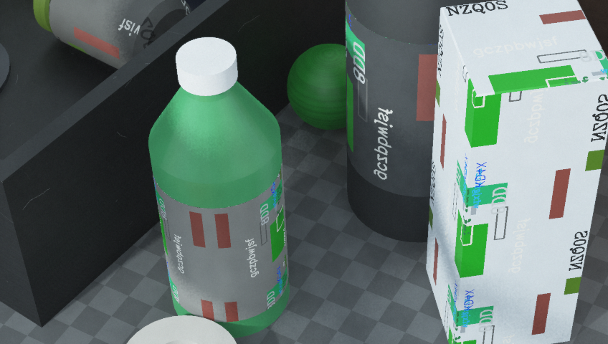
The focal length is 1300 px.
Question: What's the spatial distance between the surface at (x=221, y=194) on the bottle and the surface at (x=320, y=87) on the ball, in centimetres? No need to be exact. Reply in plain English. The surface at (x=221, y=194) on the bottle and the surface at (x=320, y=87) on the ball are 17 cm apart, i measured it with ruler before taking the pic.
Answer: It comes to 17 cm.

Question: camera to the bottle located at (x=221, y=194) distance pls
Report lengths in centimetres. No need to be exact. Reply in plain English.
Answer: That's 61 cm.

